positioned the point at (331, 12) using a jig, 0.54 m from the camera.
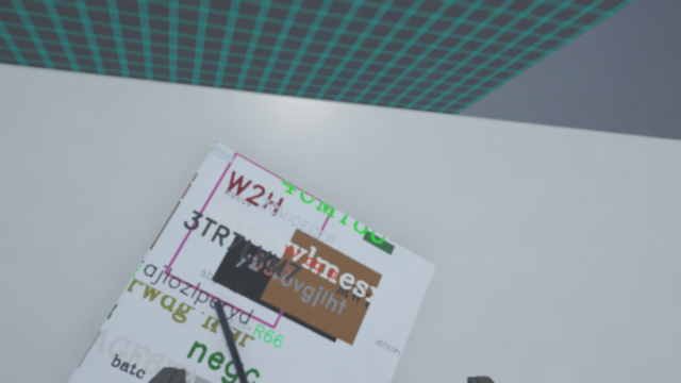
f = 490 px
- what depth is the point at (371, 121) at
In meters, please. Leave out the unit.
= 0.293
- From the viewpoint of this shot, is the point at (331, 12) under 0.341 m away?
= no
